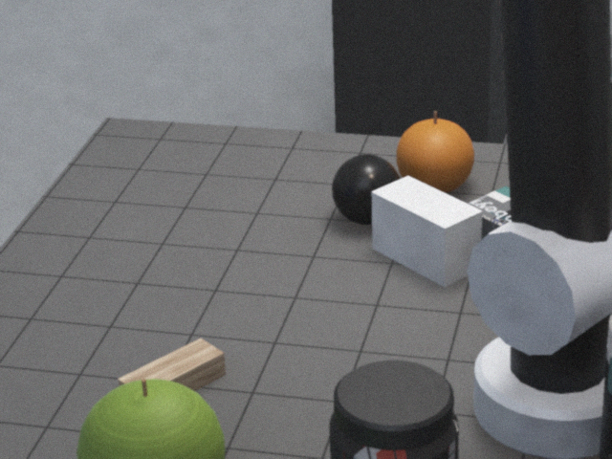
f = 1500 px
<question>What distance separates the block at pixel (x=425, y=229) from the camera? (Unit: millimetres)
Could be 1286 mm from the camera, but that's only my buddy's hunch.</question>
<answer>Around 1044 mm.</answer>
